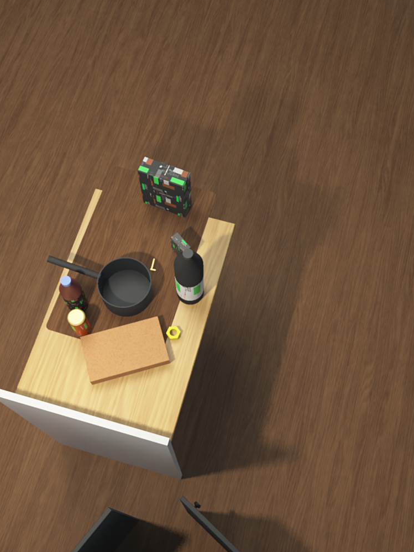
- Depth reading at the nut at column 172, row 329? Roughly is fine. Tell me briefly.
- Maybe 2.1 m.
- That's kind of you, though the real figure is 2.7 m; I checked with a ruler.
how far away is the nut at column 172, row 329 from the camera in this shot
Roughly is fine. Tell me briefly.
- The depth is 2.7 m.
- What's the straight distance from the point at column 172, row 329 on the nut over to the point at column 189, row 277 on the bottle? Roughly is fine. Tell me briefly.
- It comes to 0.3 m.
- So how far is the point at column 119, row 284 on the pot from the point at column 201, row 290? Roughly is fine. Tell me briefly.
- 0.4 m
